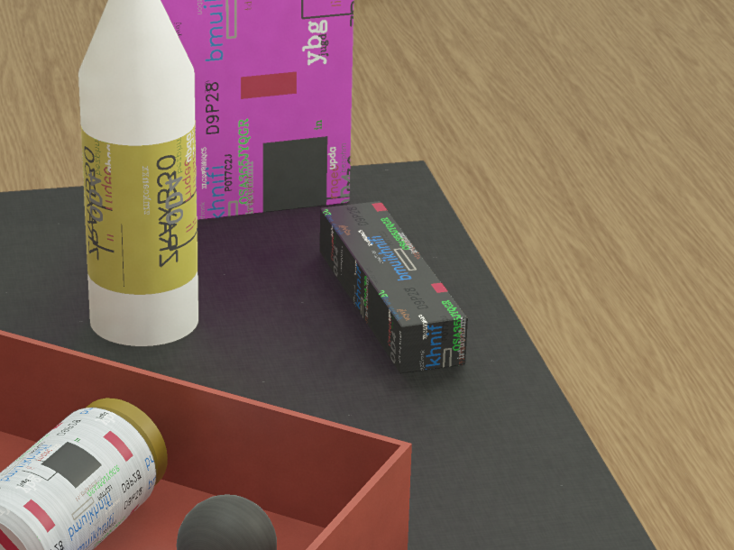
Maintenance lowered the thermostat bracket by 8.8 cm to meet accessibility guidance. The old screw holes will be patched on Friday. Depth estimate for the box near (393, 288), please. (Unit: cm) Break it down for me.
Real size ≈ 5.7 cm
Opposite edges: (358, 308), (427, 263)
Apparent size = √((427 − 358)² + (308 − 263)²) = 82 px
Focal length ≈ 2130 px
Distance = focal length × real size ÷ apparent size = 2130 × 5.7 ÷ 82 = 148.1 cm
